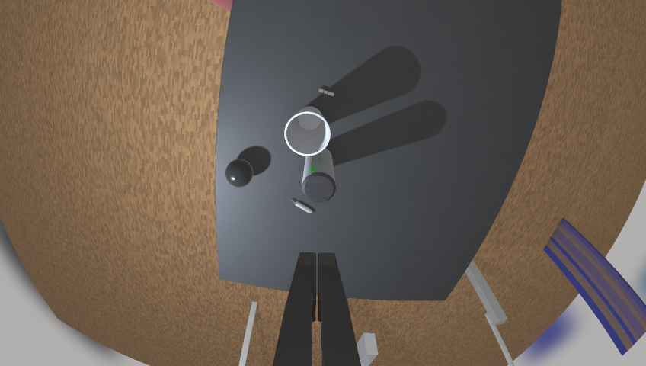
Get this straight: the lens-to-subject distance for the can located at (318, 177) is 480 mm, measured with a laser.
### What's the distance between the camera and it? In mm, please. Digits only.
480

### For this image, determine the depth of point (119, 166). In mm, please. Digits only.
1738

